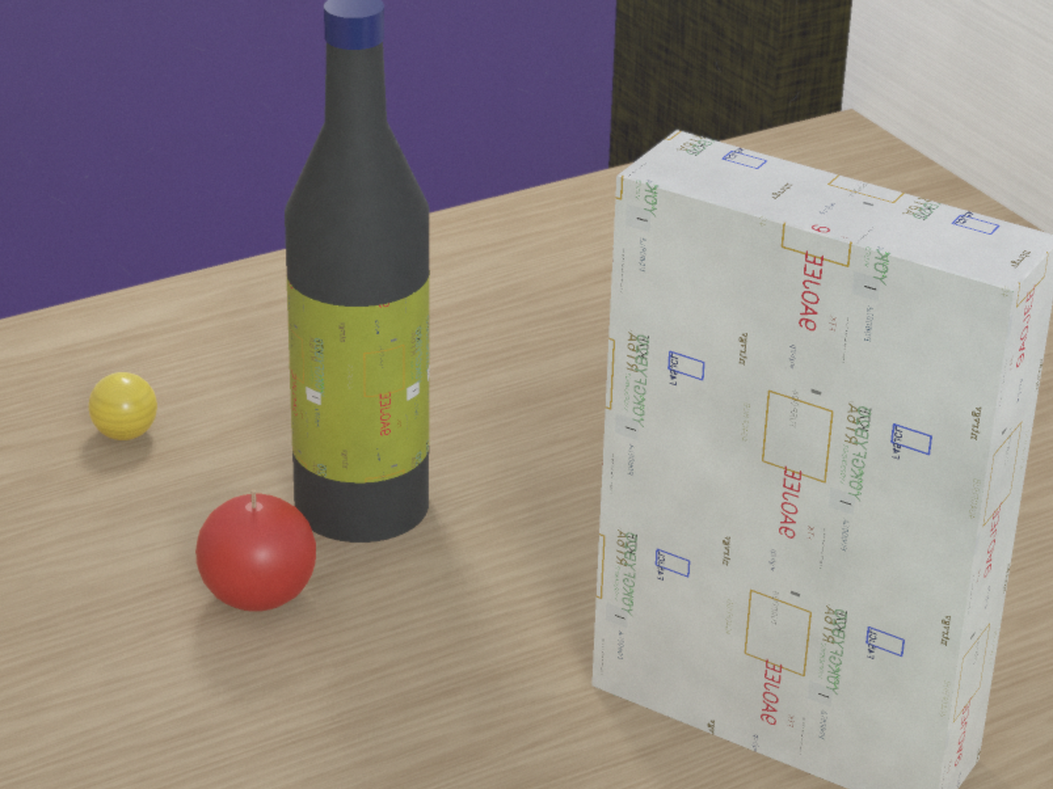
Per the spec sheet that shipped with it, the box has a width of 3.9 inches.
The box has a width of 3.9 inches.
